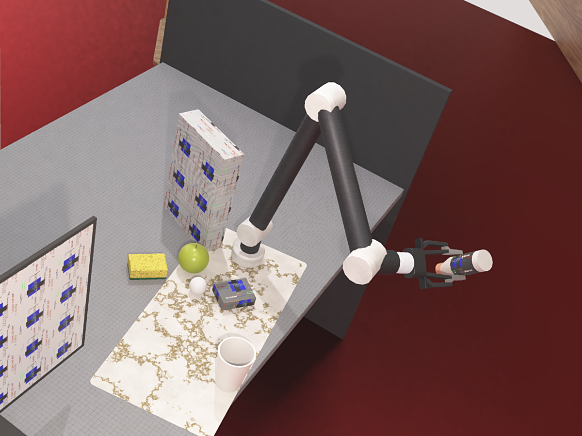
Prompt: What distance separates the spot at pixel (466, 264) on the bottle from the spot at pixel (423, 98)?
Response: 74.2 cm

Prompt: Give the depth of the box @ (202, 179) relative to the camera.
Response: 187.1 cm

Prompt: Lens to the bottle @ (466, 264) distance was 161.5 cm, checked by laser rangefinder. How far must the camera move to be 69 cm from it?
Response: 92.5 cm

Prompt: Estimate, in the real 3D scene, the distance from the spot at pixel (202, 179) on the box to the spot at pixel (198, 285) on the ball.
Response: 26.1 cm

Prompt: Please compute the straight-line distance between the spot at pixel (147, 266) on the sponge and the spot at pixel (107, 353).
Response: 25.5 cm

